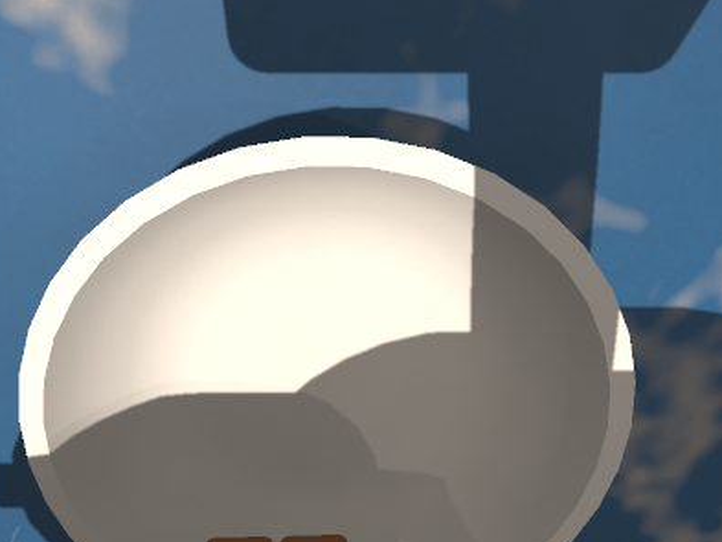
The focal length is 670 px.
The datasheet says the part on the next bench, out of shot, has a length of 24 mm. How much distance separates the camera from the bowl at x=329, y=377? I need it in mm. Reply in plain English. Along the camera's viewing axis, the bowl at x=329, y=377 is 100 mm out.
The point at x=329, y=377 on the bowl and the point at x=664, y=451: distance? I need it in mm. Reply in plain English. Taking depth into account, the point at x=329, y=377 on the bowl and the point at x=664, y=451 are 59 mm apart.
